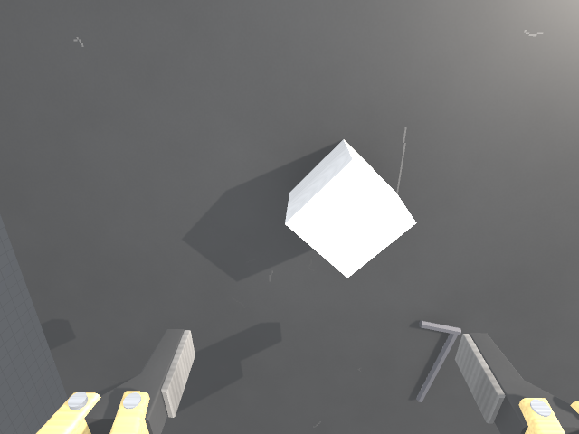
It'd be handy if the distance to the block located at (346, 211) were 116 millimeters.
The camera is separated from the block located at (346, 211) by 119 millimeters.
